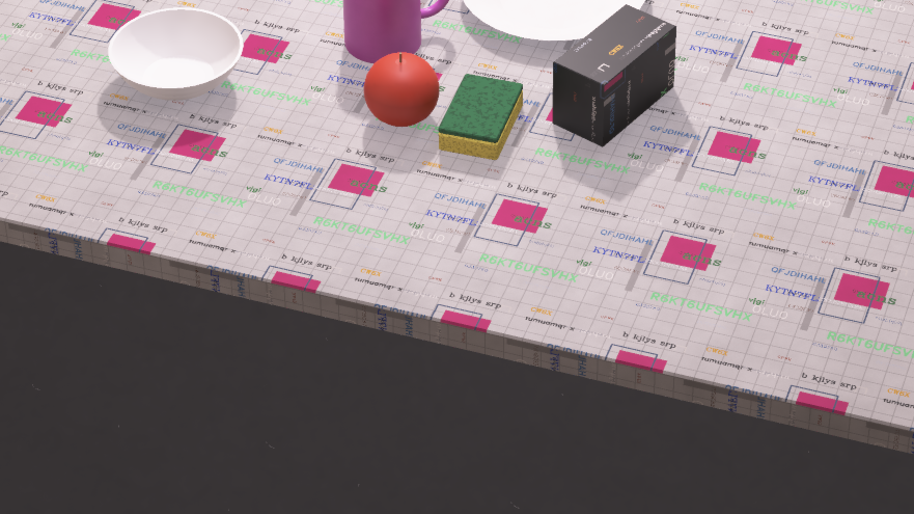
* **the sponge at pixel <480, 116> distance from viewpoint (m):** 2.7
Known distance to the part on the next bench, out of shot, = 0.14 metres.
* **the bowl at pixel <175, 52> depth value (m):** 2.8
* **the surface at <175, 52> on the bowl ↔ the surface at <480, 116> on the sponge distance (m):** 0.3
